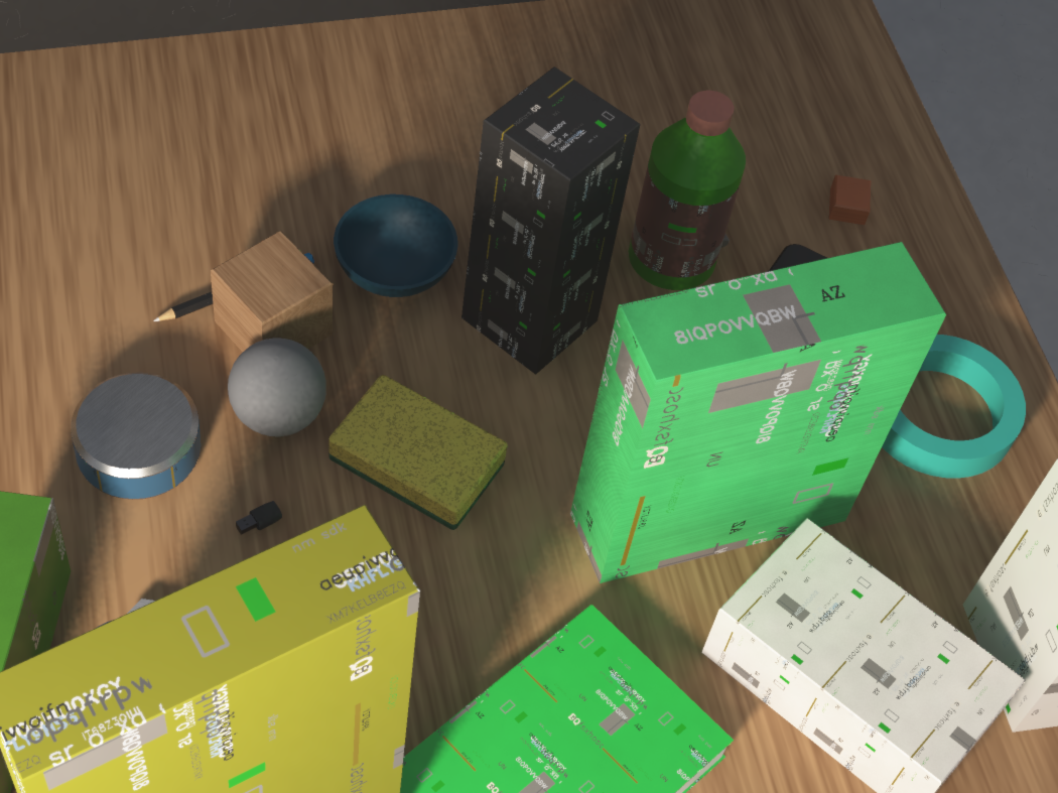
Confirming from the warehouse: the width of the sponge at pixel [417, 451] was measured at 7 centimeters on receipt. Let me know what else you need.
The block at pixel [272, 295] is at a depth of 116.4 centimeters.
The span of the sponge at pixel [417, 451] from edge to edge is 7 centimeters.
